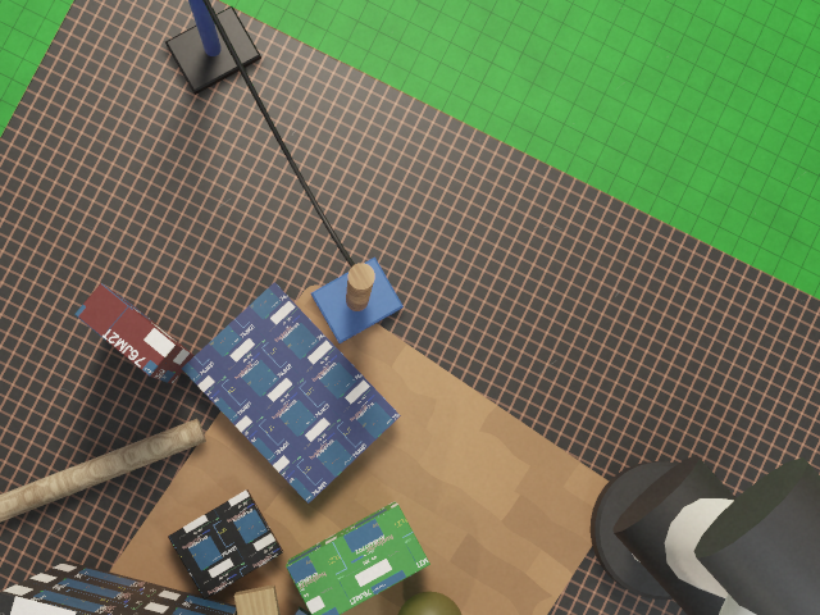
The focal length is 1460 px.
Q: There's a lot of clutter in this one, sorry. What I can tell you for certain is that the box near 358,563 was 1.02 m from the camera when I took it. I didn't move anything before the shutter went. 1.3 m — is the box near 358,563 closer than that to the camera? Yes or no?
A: Yes.
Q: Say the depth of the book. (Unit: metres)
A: 1.07 m.
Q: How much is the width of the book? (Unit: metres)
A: 0.09 m.
